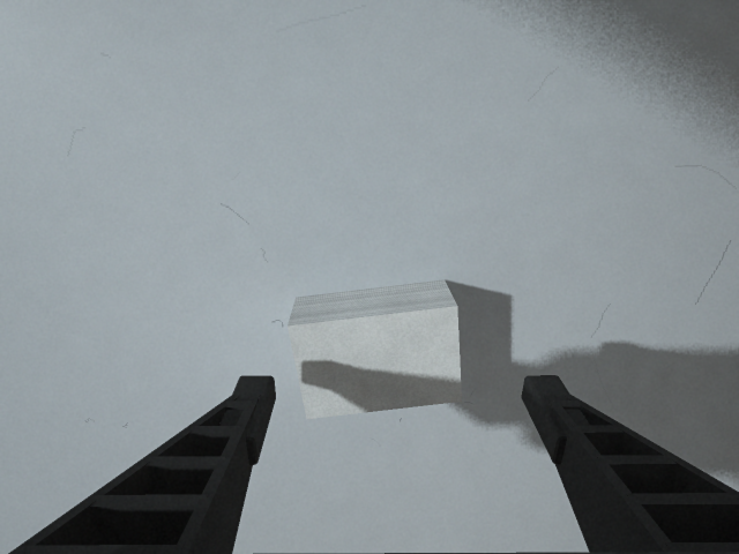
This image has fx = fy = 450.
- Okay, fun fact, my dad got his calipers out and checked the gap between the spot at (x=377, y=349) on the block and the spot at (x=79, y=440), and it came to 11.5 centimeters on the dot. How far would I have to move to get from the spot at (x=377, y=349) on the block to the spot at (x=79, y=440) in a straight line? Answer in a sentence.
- The vector from the spot at (x=377, y=349) on the block to the spot at (x=79, y=440) has a length of 11.5 centimeters.
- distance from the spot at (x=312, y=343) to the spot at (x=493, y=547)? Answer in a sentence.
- Measured in 3D, the distance from the spot at (x=312, y=343) to the spot at (x=493, y=547) is 12.9 centimeters.
